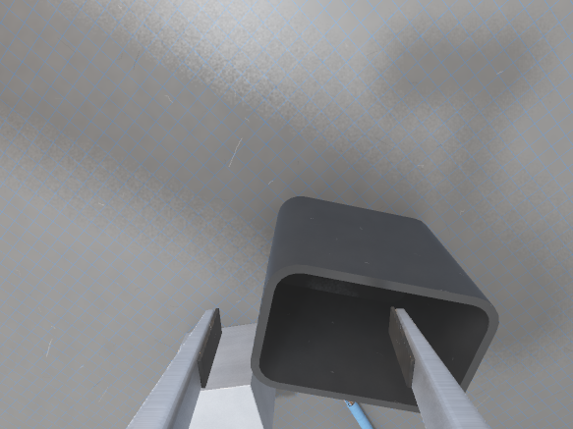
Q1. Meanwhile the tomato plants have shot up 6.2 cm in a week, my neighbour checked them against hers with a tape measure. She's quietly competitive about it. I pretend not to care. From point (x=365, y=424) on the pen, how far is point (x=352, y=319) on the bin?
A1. 12.5 cm.

